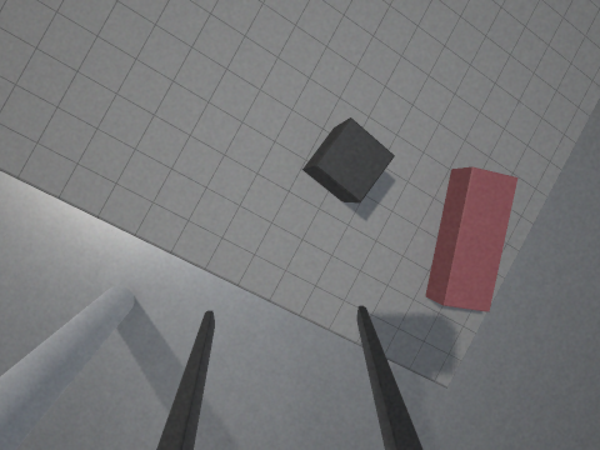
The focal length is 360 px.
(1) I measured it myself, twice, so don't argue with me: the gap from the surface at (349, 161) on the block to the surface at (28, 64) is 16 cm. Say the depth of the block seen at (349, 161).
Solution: approx. 17.6 cm
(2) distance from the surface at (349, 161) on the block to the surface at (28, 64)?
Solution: 16 cm
